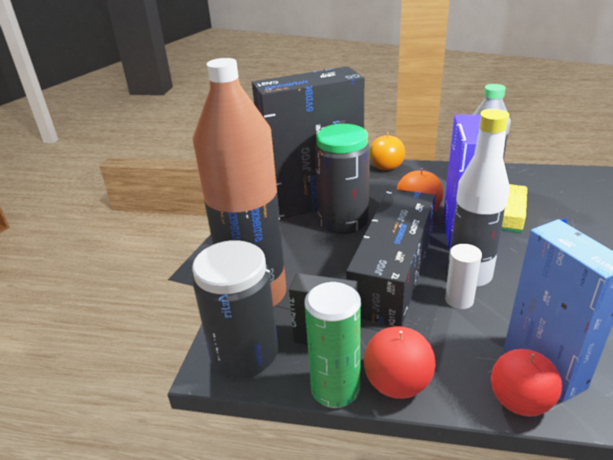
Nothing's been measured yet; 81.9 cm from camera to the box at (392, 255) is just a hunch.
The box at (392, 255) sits 64.1 cm from the camera.
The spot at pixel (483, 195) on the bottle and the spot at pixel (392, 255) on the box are 13 cm apart.
